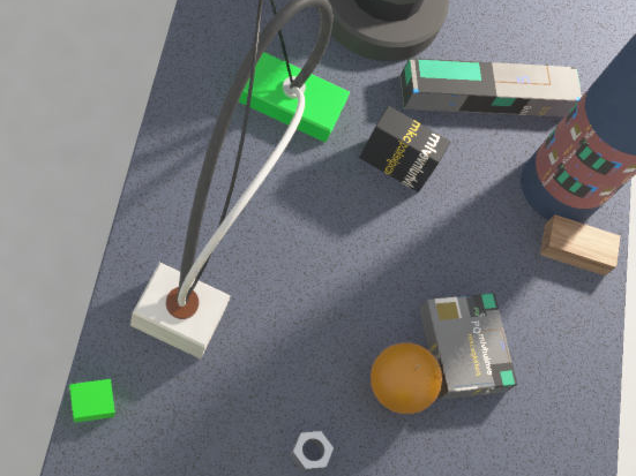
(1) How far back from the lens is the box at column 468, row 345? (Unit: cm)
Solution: ~99.7 cm
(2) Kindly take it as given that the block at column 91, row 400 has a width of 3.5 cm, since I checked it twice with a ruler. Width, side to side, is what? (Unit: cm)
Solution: 3.5 cm
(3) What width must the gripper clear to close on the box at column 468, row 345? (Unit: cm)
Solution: ~7.3 cm
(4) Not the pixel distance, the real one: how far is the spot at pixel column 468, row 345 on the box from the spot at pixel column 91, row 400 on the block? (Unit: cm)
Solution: ~35.4 cm
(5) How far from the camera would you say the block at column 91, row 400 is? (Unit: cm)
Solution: ~93.1 cm
